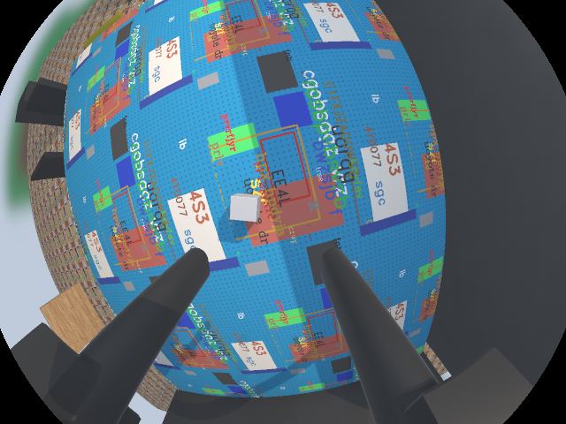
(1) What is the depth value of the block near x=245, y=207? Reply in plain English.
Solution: It's 296 mm away.
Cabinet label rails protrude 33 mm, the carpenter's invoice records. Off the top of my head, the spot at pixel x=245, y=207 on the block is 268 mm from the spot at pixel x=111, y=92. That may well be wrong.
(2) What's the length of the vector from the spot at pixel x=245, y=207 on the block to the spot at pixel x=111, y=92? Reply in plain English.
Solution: 508 mm or so.
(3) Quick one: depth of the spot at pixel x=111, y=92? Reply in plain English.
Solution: The spot at pixel x=111, y=92 sits about 287 mm away.
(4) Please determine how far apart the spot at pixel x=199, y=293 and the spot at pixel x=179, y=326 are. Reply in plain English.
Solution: It comes to 161 mm.
